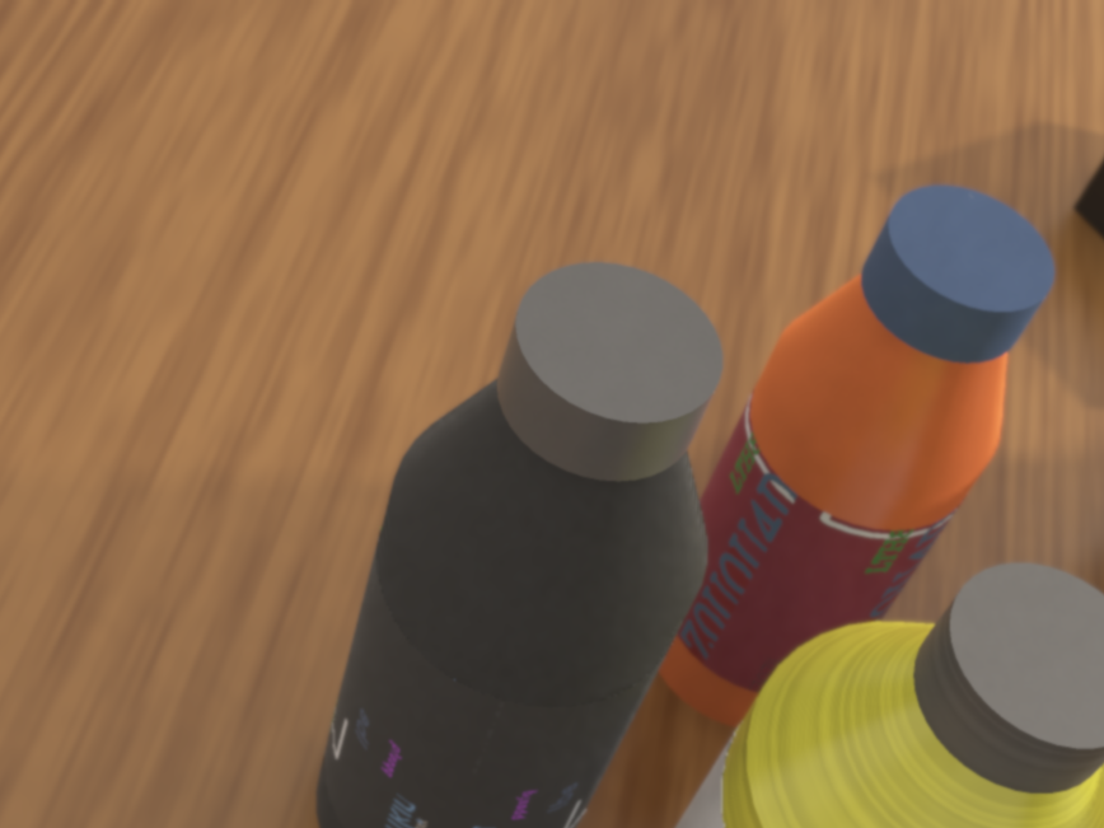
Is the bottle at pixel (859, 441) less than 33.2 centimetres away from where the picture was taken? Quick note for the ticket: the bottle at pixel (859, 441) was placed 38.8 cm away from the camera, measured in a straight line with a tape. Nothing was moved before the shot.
No

